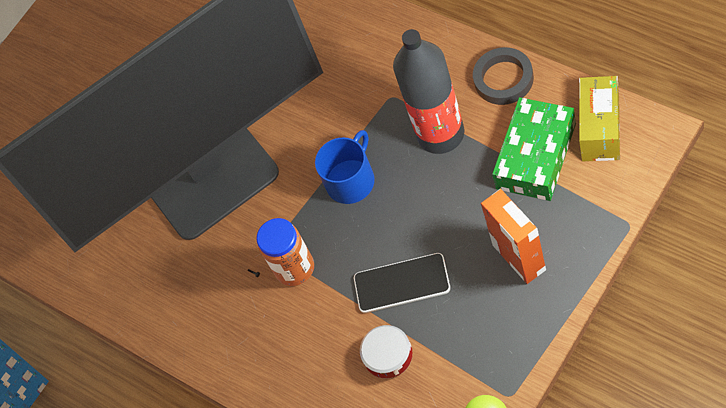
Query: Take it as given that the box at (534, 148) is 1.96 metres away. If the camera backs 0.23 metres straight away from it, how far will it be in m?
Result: 2.19 metres
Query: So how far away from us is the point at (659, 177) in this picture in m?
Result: 1.95 metres
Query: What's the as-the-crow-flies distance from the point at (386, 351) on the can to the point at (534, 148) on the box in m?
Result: 0.36 metres
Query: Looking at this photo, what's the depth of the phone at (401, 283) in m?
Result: 1.95 metres
